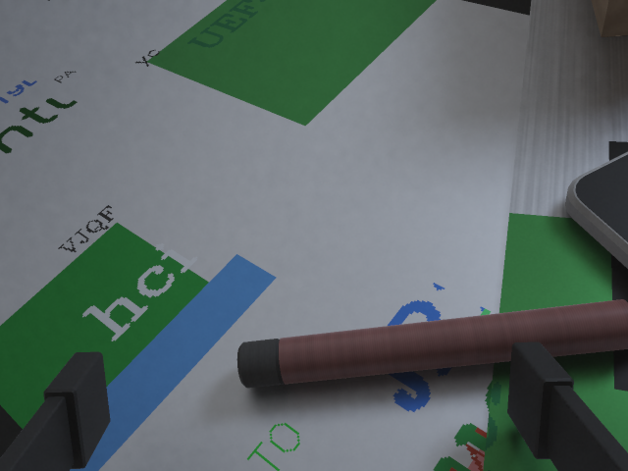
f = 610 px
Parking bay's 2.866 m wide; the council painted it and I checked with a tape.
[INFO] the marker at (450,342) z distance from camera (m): 0.159
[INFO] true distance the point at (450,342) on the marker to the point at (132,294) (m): 0.106
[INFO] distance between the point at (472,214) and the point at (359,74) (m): 0.09
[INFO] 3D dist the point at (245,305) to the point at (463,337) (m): 0.069
